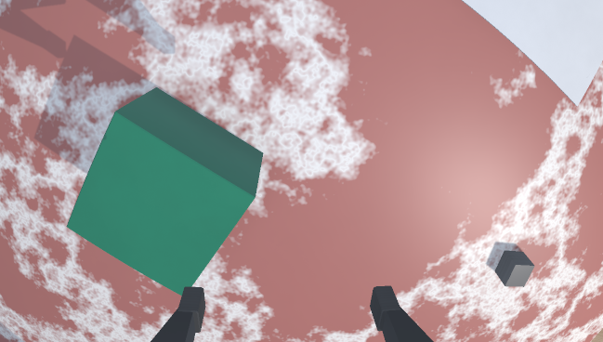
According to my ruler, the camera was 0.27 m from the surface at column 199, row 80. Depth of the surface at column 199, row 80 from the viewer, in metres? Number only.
0.27
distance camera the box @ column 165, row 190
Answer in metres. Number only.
0.218
